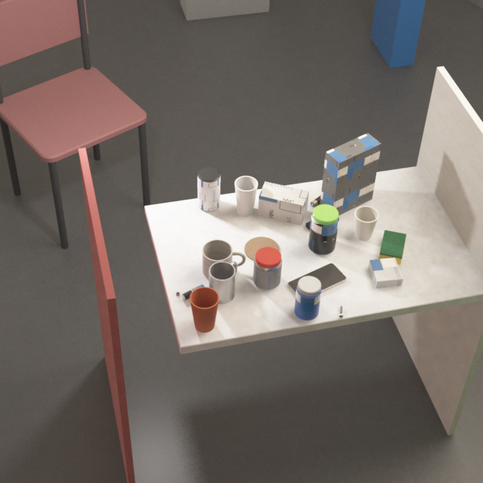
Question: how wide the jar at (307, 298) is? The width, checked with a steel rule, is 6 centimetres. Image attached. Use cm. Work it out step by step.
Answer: Actual size ~ 6.0 cm (your figure)
So the width is 6.0 cm.
